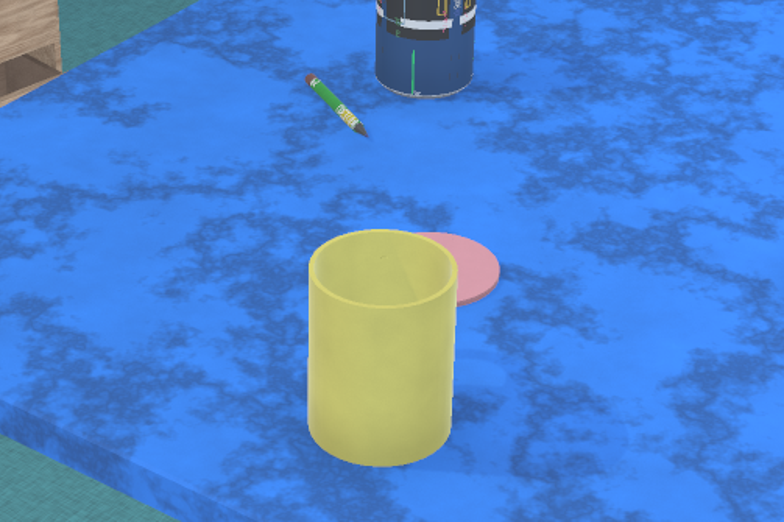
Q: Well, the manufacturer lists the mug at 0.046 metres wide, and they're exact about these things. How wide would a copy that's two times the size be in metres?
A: 0.092 metres
